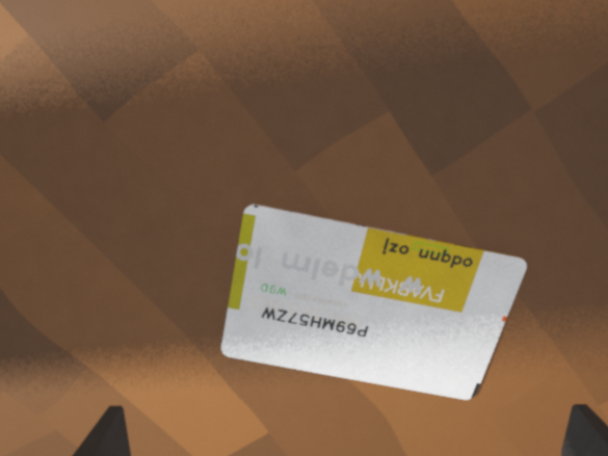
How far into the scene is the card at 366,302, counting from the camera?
16.7cm from the camera.
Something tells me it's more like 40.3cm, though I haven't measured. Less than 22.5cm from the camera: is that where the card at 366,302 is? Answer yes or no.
Yes.
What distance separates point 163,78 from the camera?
It's roughly 14.4cm from the lens.
